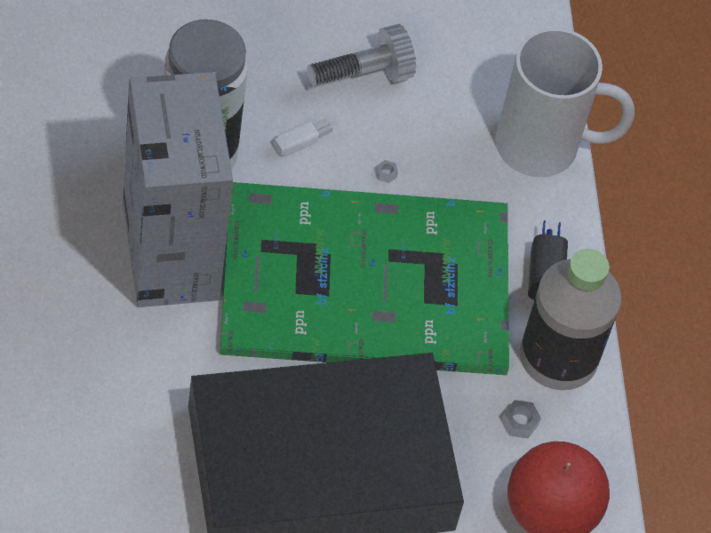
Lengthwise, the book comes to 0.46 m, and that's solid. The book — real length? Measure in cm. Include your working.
Actual span = 46.0 cm (as stated)
No estimate is needed, so the answer is 46.0 cm.
